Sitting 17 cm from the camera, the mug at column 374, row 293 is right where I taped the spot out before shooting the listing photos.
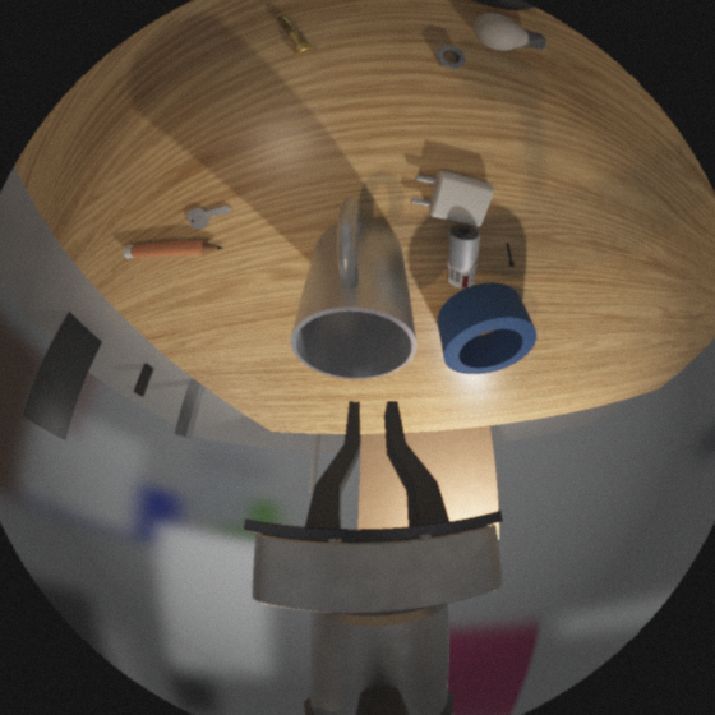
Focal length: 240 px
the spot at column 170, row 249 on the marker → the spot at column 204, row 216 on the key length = 7 cm
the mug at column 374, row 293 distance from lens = 17 cm
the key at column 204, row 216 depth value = 21 cm
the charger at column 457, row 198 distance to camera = 18.4 cm
